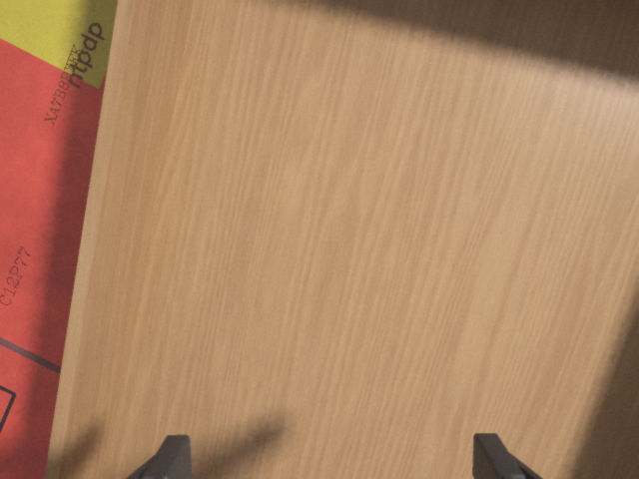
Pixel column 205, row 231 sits 20cm from the camera.
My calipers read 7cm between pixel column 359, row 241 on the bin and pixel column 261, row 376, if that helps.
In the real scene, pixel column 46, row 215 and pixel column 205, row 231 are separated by 7cm, point to point.
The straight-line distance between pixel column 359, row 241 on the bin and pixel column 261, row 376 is 7cm.
